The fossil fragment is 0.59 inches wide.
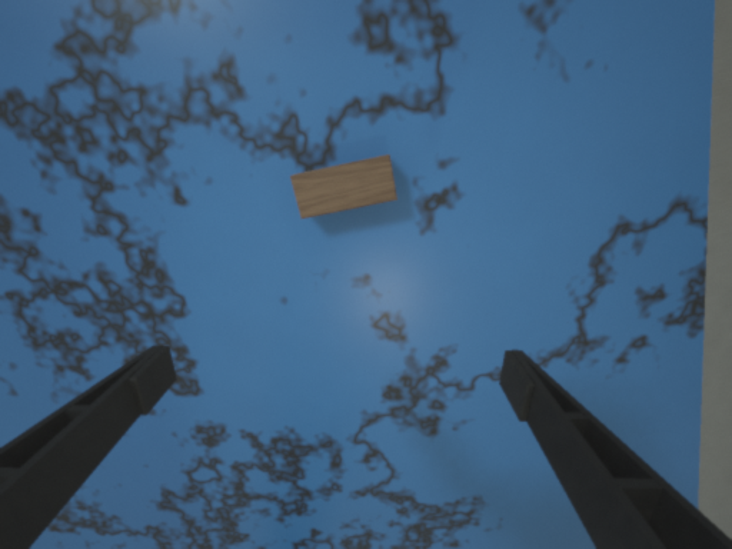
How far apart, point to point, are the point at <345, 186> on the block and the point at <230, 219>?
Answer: 3.4 inches
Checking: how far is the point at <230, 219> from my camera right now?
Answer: 9 inches
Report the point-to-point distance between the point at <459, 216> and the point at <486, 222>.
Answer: 0.8 inches
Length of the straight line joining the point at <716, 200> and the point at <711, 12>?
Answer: 54.5 inches
